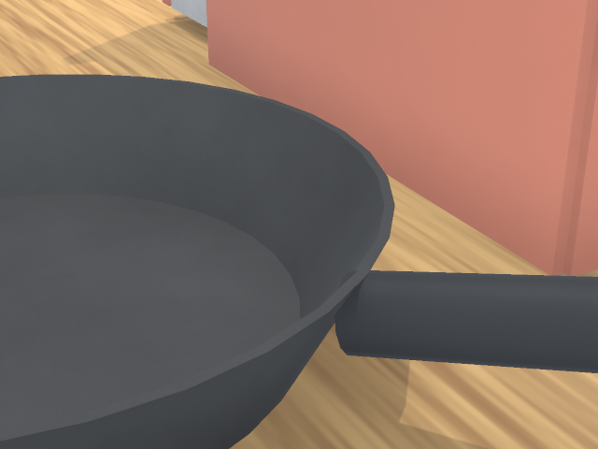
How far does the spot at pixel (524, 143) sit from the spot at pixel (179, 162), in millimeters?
roughly 132 millimeters
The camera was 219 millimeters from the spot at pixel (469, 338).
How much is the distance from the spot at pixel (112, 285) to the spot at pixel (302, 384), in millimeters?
I get 80 millimeters.
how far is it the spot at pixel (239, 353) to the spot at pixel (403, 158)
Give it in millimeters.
Straight line: 147 millimeters.
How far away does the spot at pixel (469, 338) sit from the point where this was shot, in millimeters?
219 millimeters.
